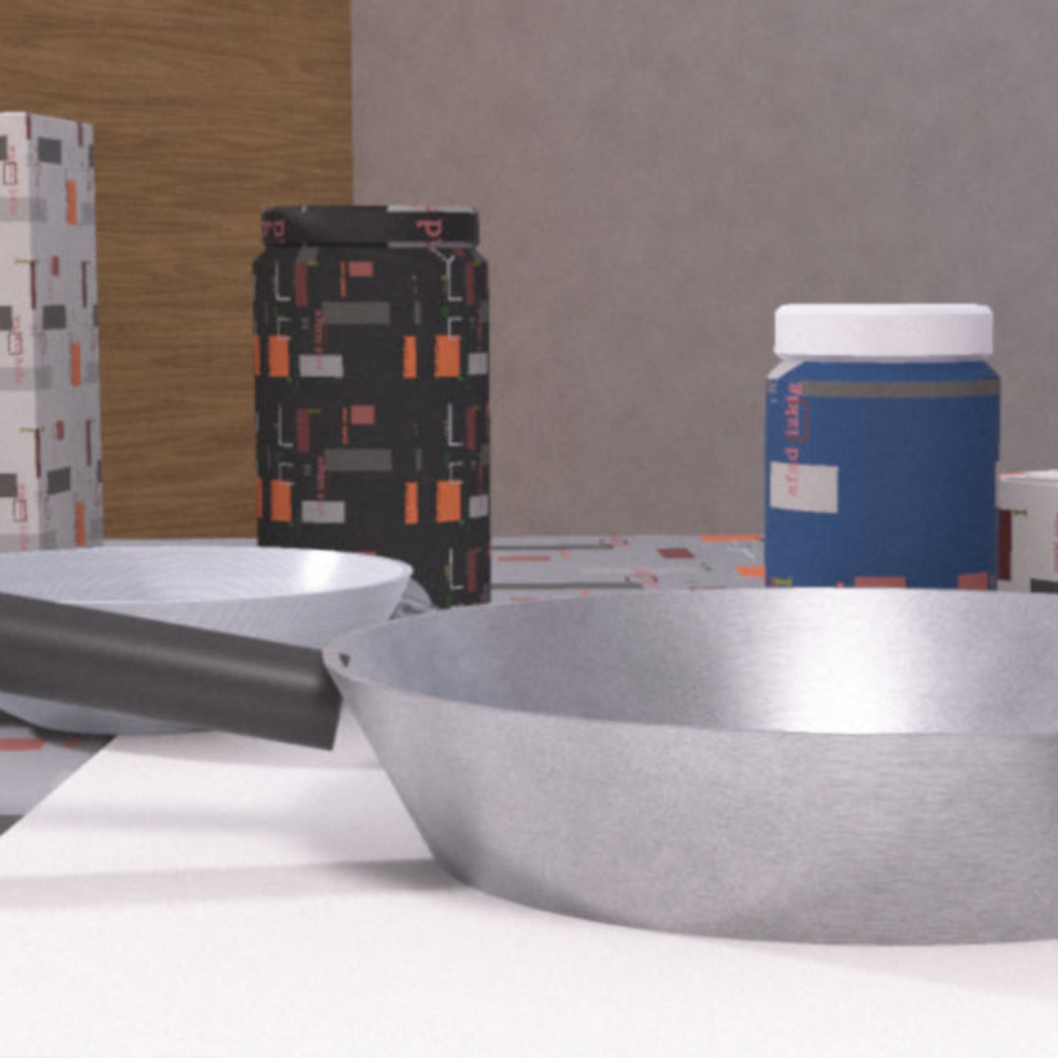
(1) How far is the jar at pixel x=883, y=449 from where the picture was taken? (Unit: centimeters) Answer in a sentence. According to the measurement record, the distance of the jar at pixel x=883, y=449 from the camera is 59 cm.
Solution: The camera is separated from the jar at pixel x=883, y=449 by 59 cm.
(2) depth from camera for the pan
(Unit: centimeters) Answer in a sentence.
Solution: The depth of the pan is 41 cm.
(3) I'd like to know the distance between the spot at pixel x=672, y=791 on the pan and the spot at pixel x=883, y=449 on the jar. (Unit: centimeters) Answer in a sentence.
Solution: The distance from the spot at pixel x=672, y=791 on the pan to the spot at pixel x=883, y=449 on the jar is 20 cm.
